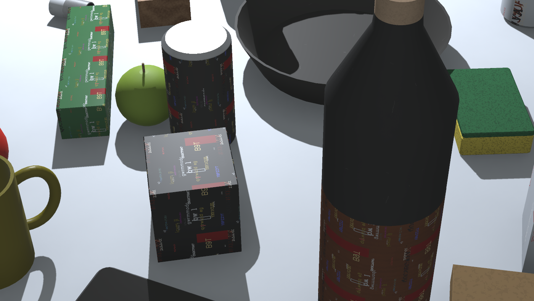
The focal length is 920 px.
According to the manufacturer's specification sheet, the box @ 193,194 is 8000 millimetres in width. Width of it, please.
8000 millimetres can't be right. It looks like about 74 millimetres.

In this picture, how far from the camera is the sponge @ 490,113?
approximately 915 millimetres

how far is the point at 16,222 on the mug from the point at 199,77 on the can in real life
approximately 212 millimetres

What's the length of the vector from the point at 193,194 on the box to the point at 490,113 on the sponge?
approximately 331 millimetres

